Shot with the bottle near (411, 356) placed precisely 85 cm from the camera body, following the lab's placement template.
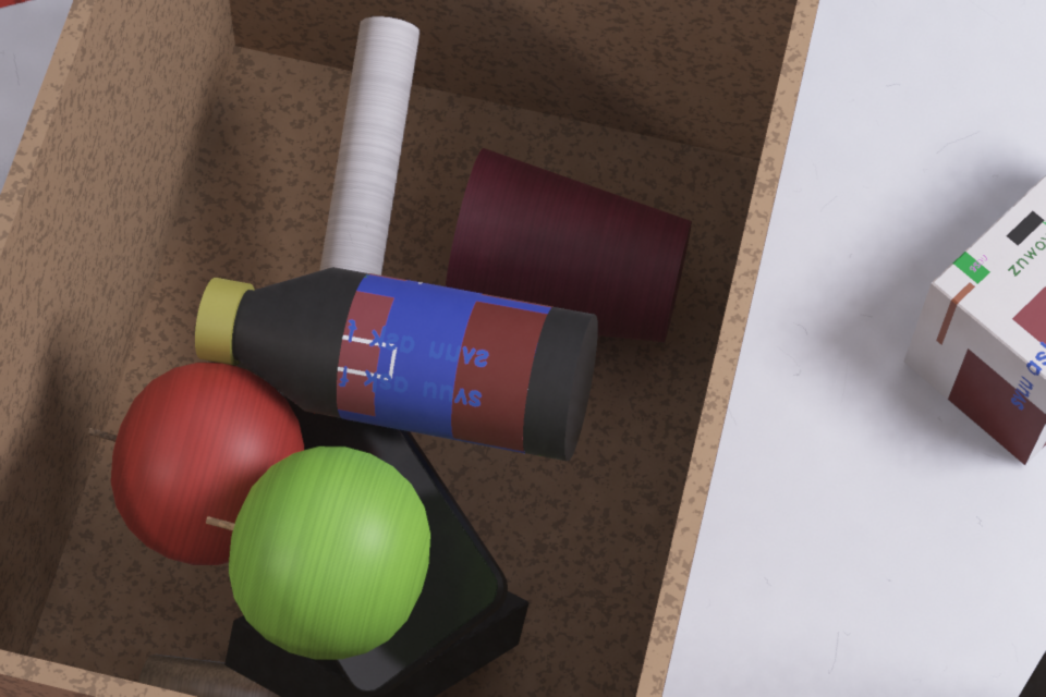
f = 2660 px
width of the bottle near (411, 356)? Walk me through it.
Distance = 85.0 cm, as given
Edge pixels: (380, 425), (407, 280)
Size in the image = sqrt((407 - 380)^2 + (425 - 280)^2) = 147 px
Physical size = distance * size in the image / focal length = 85.0 * 147 / 2660 = 4.7 cm
